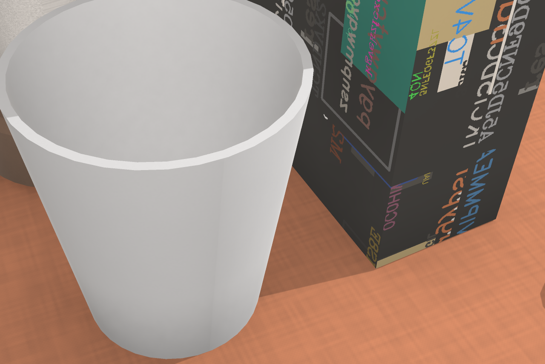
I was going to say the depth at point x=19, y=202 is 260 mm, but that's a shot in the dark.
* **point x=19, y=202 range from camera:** 330 mm
